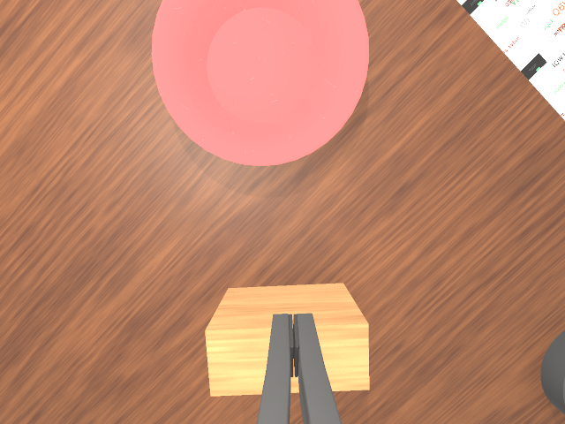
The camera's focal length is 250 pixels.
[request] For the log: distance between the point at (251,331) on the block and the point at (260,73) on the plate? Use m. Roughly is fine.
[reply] 0.17m.
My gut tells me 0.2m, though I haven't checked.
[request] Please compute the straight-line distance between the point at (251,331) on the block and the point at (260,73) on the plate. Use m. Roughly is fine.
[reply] 0.17m.
